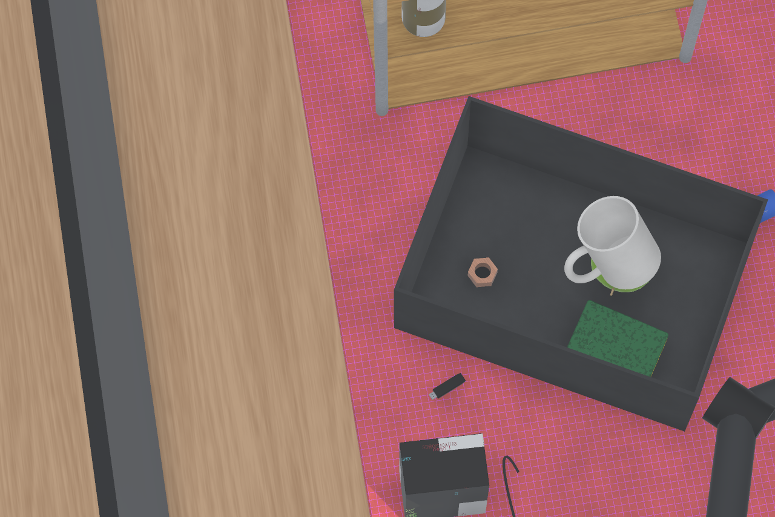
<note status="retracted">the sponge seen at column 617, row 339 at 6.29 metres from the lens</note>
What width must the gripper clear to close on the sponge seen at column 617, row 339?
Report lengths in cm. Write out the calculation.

Depth ~ 343.3 cm
Edges: (609, 361), (628, 316)
Size in the image = sqrt((628 - 609)**2 + (361 - 316)**2) = 49 px
Focal length ~ 2800 px
Physical size = depth * size in the image / focal length = 343.3 * 49 / 2800 = 6.0 cm
